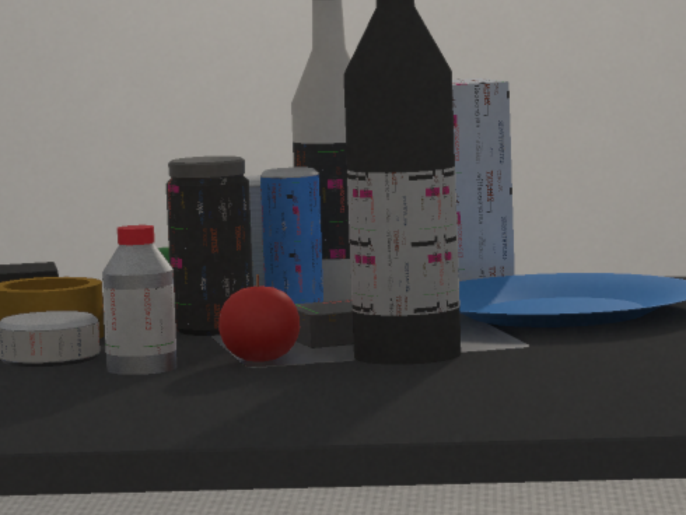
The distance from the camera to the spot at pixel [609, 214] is 20.3 feet.
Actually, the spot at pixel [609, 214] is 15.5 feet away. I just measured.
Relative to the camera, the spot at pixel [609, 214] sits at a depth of 15.5 feet.
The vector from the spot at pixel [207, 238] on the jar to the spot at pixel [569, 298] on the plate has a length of 0.9 feet.
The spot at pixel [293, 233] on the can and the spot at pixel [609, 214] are 9.7 feet apart.
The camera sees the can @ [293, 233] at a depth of 6 feet.
